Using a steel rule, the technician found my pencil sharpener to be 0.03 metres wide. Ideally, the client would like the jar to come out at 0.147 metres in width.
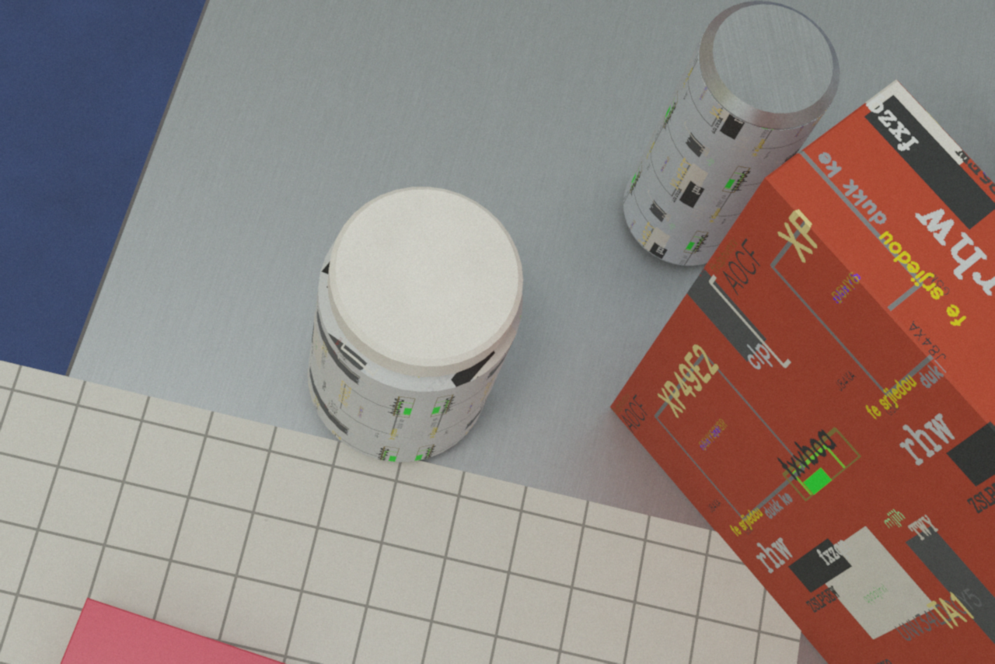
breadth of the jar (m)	0.071
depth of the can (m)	0.6
